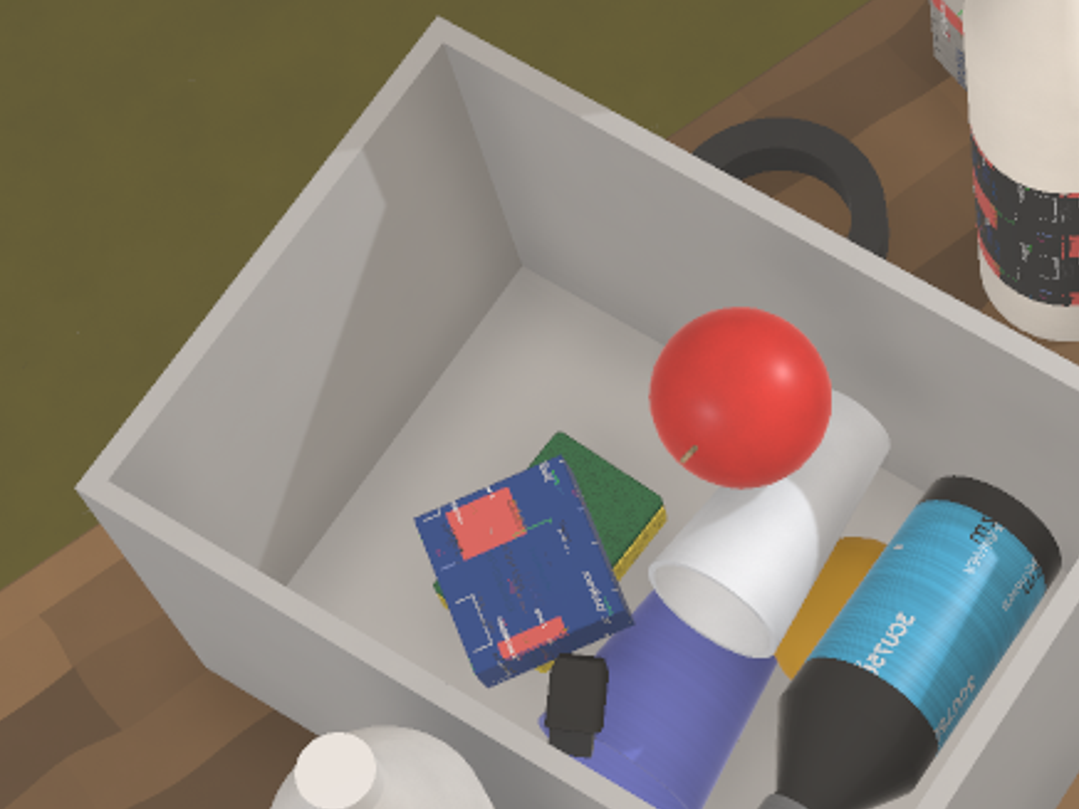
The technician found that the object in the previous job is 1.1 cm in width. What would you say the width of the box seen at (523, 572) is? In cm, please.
7 cm
